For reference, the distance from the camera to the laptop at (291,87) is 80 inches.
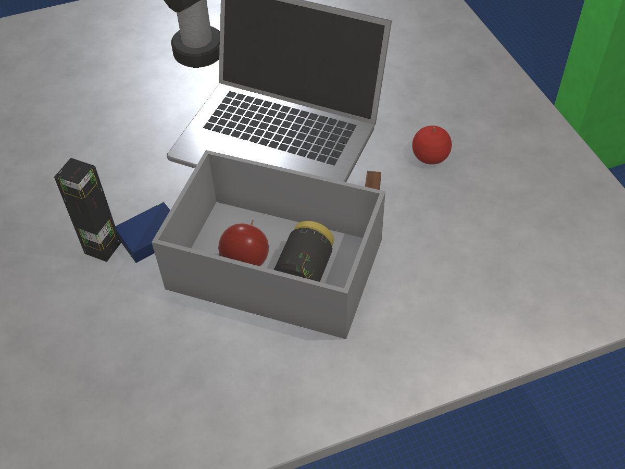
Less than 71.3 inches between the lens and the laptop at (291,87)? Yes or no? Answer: no
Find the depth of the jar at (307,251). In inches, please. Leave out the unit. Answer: 64.4
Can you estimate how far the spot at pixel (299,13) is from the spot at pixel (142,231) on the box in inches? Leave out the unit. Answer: 25.8
